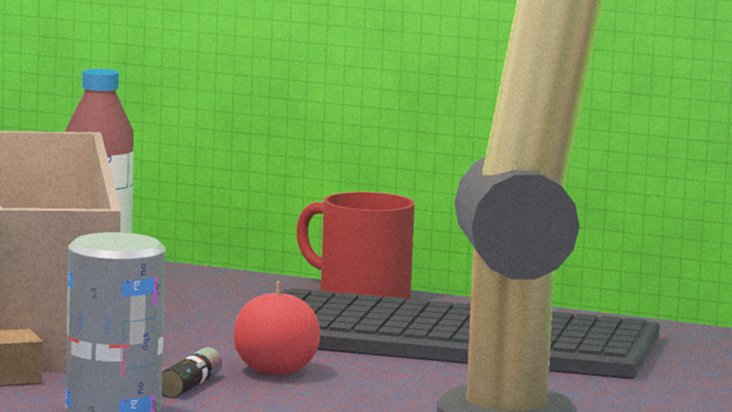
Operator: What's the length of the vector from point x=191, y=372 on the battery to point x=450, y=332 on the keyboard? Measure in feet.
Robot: The 3D distance between point x=191, y=372 on the battery and point x=450, y=332 on the keyboard comes to 0.8 ft.
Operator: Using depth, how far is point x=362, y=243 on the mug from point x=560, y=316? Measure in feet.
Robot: Measured point to point, point x=362, y=243 on the mug and point x=560, y=316 are 0.6 ft apart.
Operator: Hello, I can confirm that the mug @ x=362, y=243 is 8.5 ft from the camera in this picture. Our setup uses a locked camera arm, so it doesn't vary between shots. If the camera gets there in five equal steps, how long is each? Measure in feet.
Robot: It works out to 1.7 ft.
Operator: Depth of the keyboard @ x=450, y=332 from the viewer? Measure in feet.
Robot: The camera sees the keyboard @ x=450, y=332 at a depth of 8.1 ft.
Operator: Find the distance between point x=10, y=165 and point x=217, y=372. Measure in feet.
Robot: A string stretched from point x=10, y=165 to point x=217, y=372 would measure 1.2 ft.
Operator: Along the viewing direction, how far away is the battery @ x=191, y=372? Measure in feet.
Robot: The camera is separated from the battery @ x=191, y=372 by 7.6 ft.
